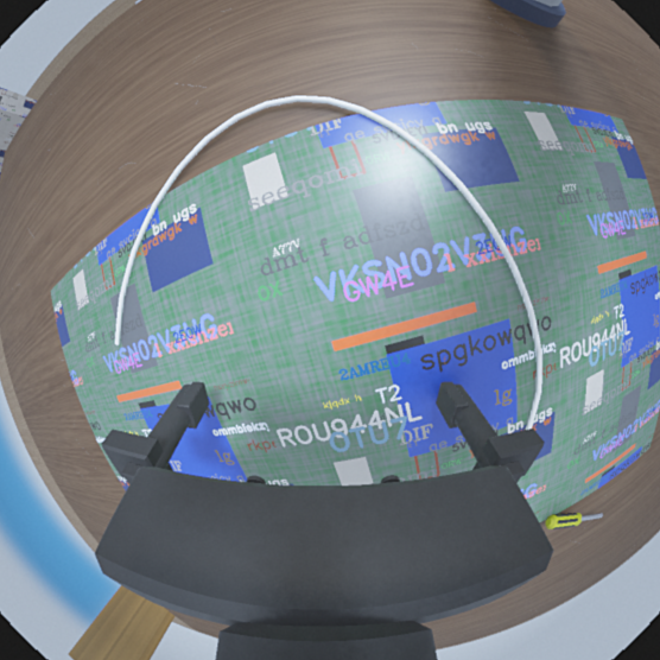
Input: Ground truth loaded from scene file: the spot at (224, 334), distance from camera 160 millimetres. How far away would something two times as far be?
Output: 320 millimetres
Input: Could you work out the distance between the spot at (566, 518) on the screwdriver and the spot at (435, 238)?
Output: 295 millimetres
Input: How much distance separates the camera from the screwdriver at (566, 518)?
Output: 145 millimetres
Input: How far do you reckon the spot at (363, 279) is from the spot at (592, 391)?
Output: 203 millimetres
